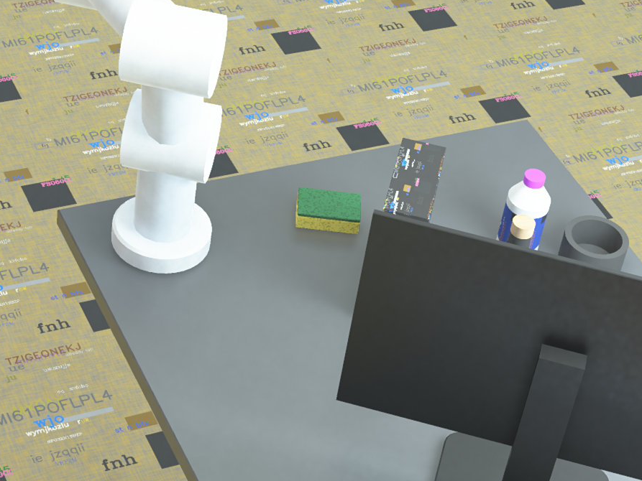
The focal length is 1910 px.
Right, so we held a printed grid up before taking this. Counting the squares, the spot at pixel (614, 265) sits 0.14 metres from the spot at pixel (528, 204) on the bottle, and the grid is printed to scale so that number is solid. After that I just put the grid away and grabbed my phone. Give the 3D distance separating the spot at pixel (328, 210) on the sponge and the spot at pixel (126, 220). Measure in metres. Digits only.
0.26
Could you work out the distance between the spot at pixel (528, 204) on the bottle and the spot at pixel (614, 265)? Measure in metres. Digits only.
0.14
